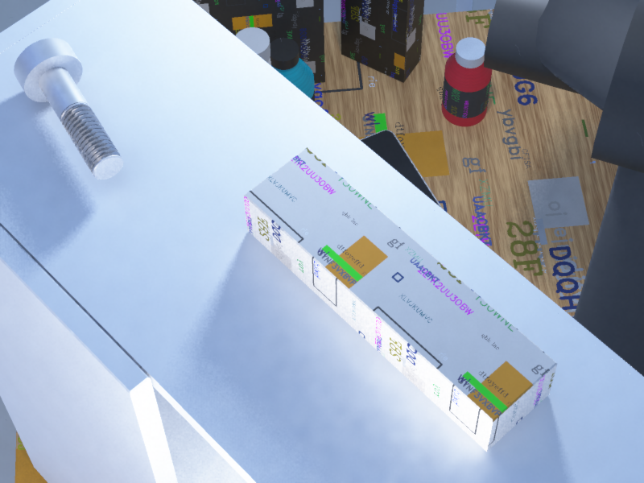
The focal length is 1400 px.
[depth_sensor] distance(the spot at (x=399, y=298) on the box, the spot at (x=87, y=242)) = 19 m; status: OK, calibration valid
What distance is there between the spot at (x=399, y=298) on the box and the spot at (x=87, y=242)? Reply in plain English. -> That 19 m doesn't fit this picture. I'd estimate 19 centimeters.
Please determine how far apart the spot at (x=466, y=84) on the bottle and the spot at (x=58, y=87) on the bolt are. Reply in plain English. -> I'd say 67.9 centimeters.
